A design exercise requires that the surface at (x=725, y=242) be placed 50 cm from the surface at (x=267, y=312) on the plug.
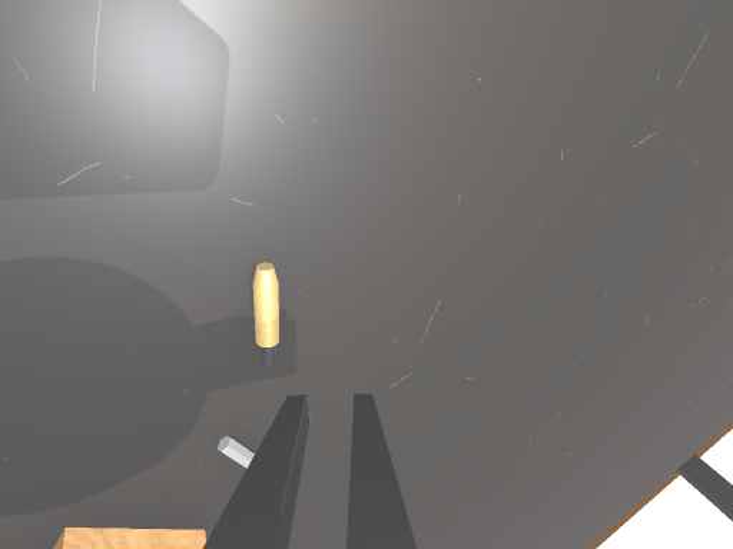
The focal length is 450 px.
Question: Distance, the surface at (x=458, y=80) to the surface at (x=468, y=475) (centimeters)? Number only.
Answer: 24

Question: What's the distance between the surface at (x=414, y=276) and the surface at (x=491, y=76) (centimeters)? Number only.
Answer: 8

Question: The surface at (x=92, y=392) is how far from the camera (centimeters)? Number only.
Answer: 16

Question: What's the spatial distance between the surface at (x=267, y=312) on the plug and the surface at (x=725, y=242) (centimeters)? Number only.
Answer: 28

